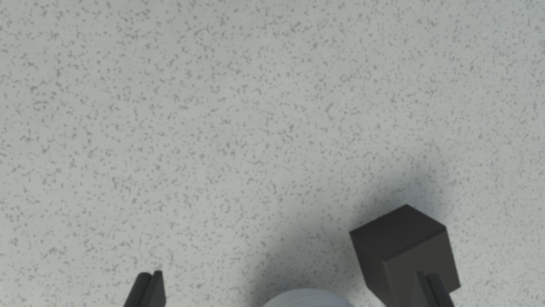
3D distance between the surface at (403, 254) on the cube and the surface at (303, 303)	0.052 m
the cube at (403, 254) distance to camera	0.221 m
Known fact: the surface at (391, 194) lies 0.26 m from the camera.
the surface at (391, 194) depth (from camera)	0.26 m
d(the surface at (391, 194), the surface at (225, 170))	0.095 m
